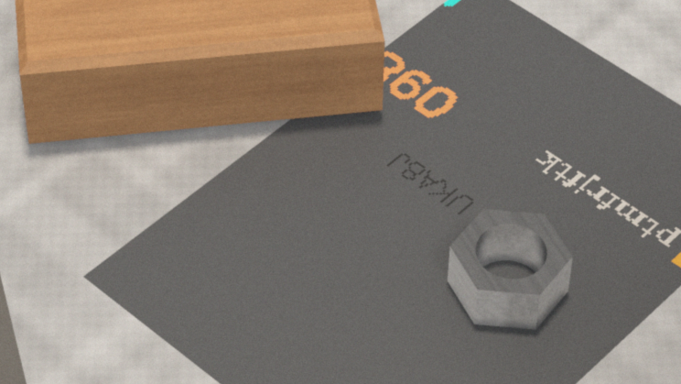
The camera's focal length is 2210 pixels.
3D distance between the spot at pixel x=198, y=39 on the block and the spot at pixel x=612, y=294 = 76 mm
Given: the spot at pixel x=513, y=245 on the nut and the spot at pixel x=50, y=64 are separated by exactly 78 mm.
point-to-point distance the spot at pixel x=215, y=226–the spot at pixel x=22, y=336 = 36 mm
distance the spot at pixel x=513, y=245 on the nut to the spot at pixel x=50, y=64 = 78 mm
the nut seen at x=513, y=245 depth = 344 mm
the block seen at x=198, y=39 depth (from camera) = 352 mm
